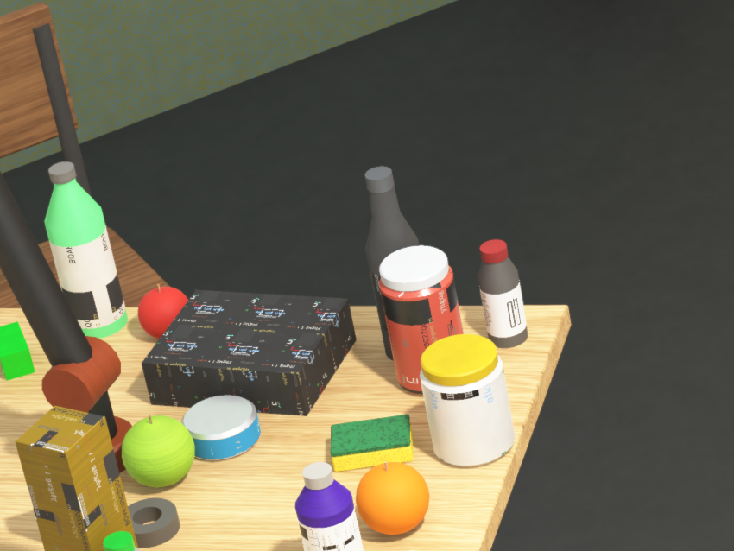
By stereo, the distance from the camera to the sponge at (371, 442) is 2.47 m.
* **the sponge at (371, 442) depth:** 2.47 m.
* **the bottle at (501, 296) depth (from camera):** 2.57 m.
